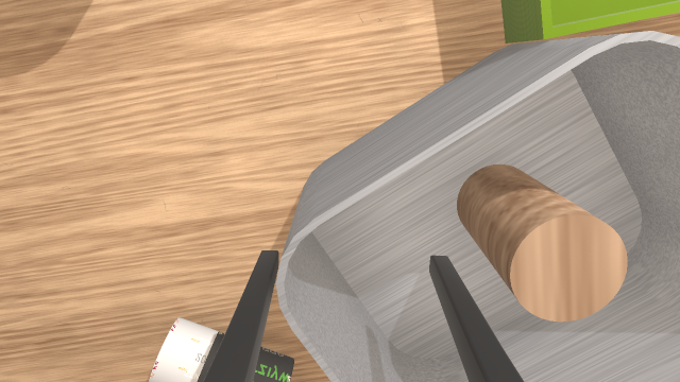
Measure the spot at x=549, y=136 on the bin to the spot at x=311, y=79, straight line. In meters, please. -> roughly 0.11 m
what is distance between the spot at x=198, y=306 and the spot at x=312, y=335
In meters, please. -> roughly 0.107 m
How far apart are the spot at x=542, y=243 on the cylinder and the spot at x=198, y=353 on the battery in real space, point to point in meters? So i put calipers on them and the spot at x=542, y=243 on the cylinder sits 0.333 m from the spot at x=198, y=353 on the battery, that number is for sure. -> 0.333 m
